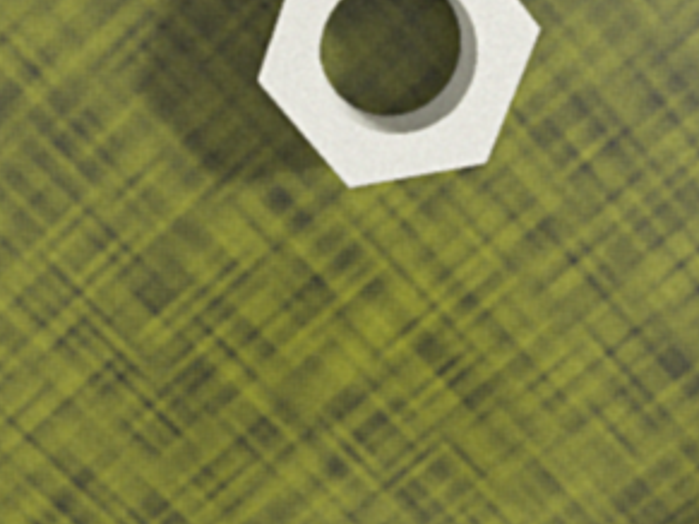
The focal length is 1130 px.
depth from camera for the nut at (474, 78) The camera is 4.7in from the nut at (474, 78).
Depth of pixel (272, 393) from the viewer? It's roughly 5.6in from the lens.
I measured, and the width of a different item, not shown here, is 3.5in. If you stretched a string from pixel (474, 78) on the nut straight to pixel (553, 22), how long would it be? About 0.7in.
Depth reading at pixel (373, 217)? 5.4in.
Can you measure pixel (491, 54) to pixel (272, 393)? About 2in apart.
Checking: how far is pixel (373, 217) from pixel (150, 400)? I'd say 1.4in.
